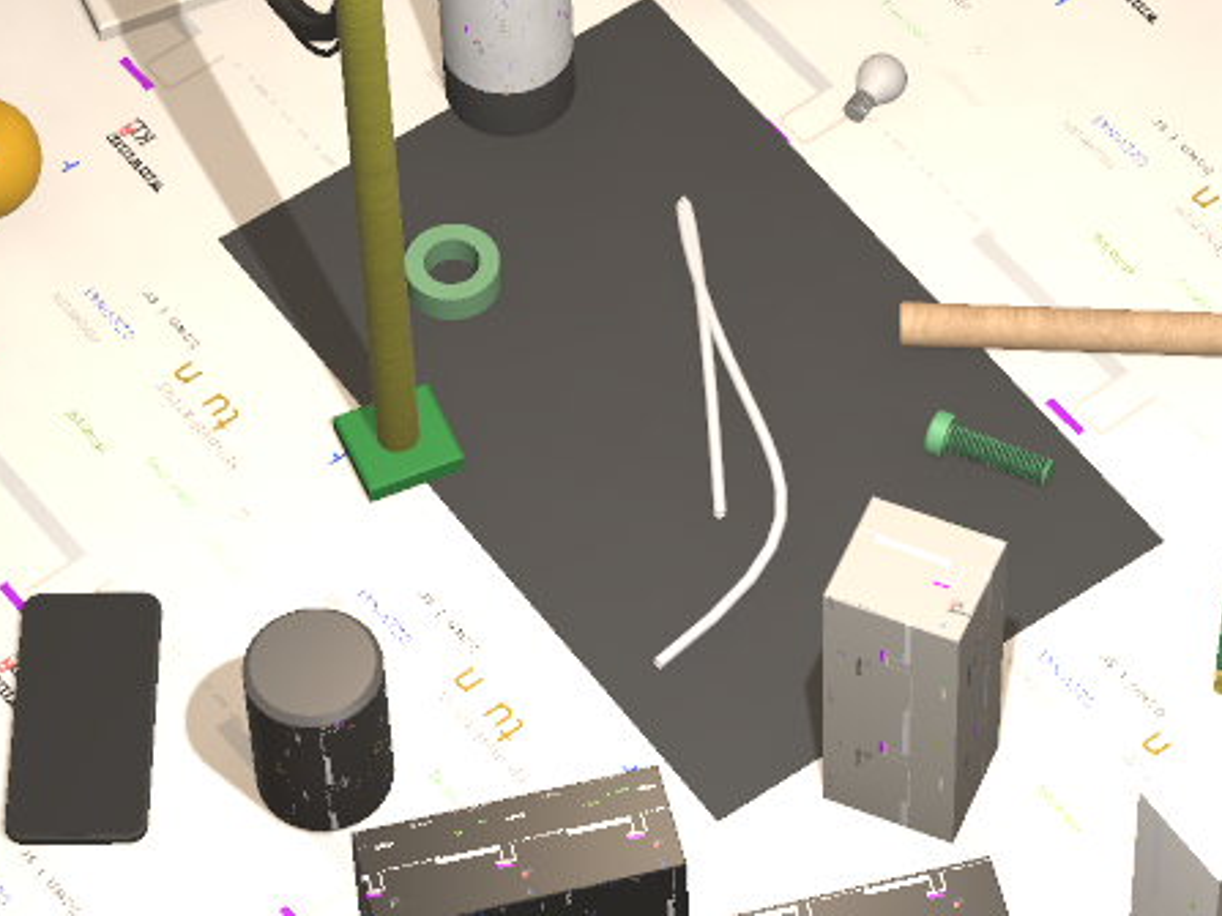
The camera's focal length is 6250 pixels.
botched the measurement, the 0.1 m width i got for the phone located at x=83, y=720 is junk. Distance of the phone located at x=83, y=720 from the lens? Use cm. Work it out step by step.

True size ≈ 7.5 cm
Opposite edges: (14, 714), (154, 723)
Size in pixels = √((154 - 14)² + (723 - 714)²) = 140 px
Distance from the camera = focal length · true size / size in pixels = 6250 · 7.5 / 140 = 334.8 cm
